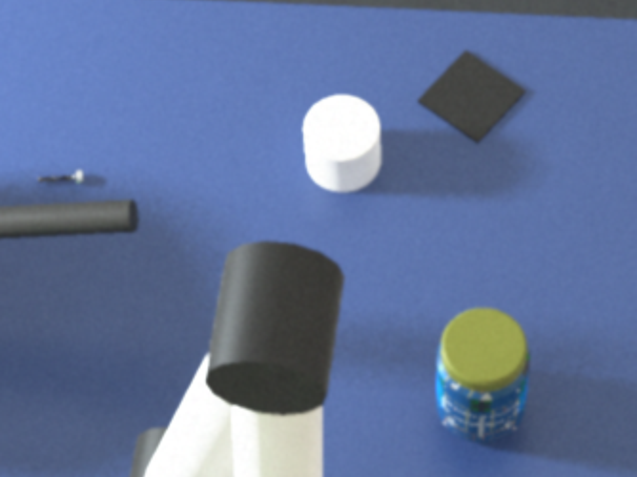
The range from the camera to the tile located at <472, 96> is 1.71 meters.
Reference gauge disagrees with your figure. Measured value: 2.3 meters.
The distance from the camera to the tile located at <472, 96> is 2.3 meters.
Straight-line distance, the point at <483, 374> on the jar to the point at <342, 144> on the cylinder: 0.32 meters.
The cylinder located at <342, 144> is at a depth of 2.21 meters.
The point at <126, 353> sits 2.18 meters from the camera.
